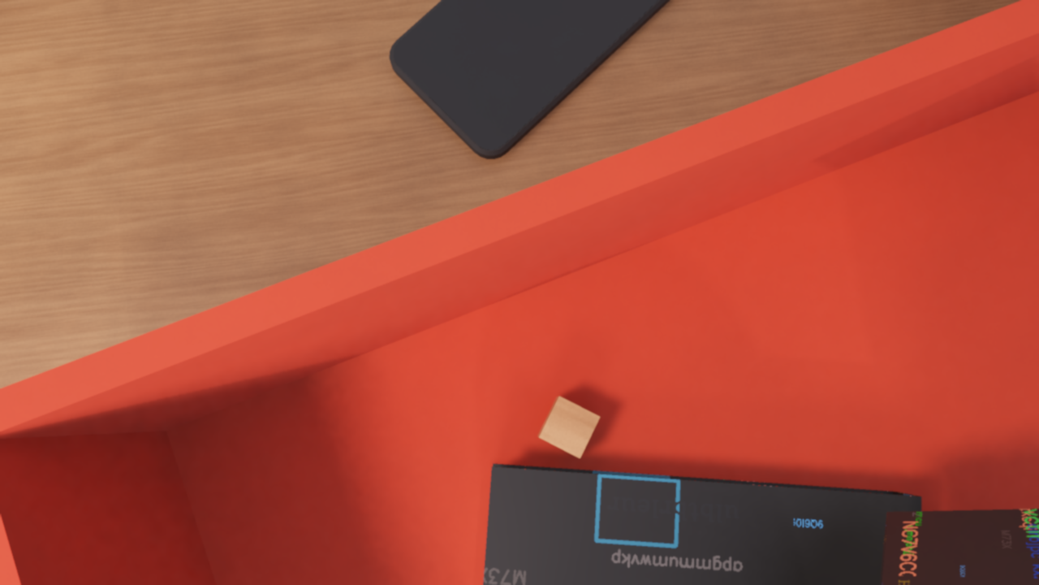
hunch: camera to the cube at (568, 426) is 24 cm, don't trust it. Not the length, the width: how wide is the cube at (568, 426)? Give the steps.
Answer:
Depth ≈ 31.2 cm
Edge pixels: (547, 416), (590, 437)
Span in the image = √((590 - 547)² + (437 - 416)²) = 48 px
Focal length ≈ 800 px
Real span = depth × span in the image / focal length = 31.2 × 48 / 800 = 1.9 cm
